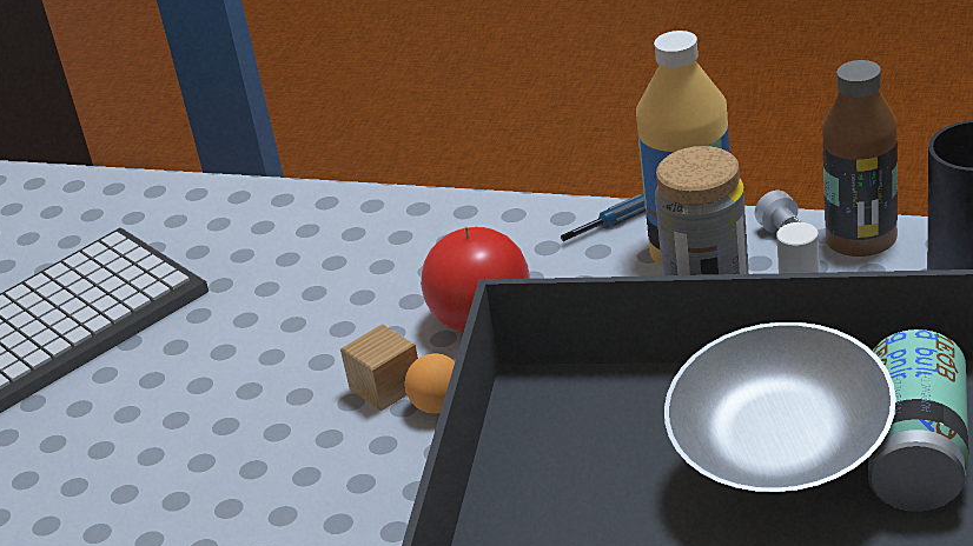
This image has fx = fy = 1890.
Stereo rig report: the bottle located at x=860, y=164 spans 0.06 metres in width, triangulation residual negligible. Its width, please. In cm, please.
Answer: I'll go with the given 6 cm.
